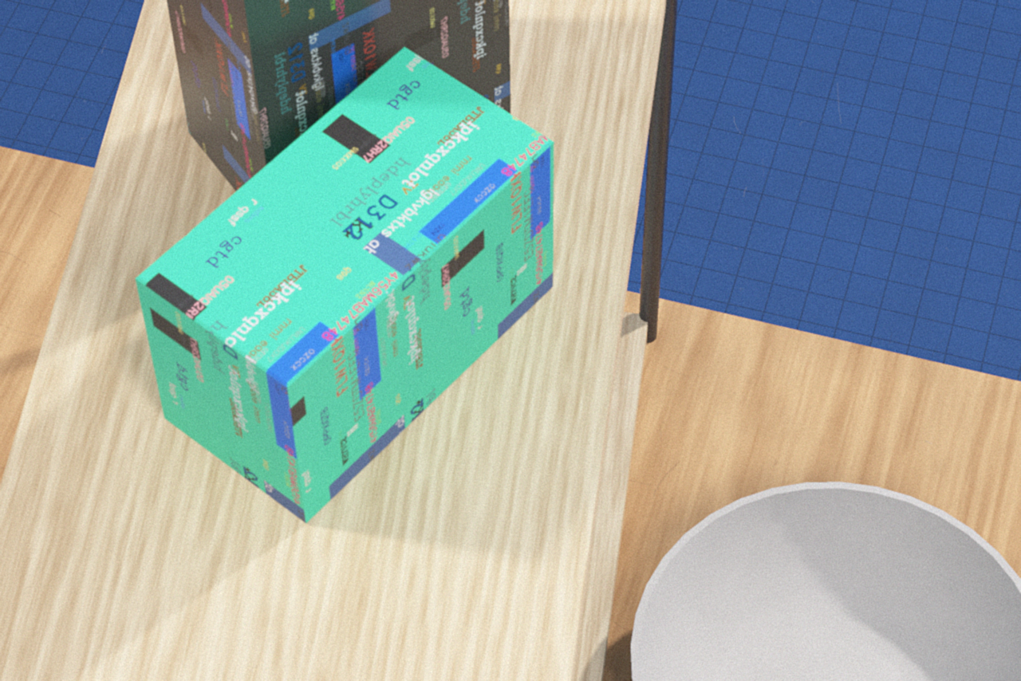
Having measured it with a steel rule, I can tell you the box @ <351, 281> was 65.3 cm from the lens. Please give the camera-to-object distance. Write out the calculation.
Depth ≈ 65.3 cm (given)
There's nothing to calculate: the depth is 65.3 cm.
